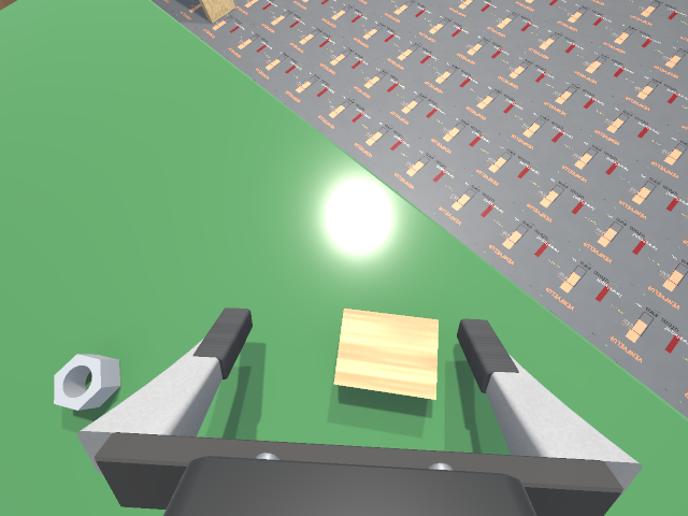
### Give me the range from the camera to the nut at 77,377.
~127 mm

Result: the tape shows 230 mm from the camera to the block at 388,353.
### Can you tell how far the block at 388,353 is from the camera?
230 mm

